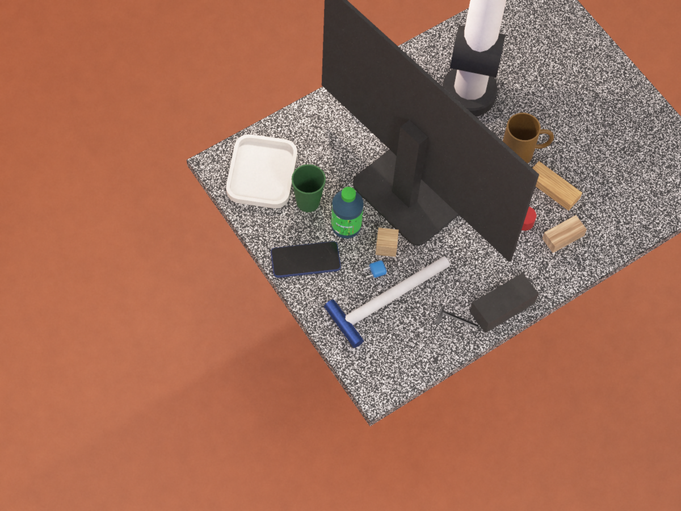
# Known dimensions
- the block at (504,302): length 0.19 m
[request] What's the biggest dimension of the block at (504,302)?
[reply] 0.19 m.
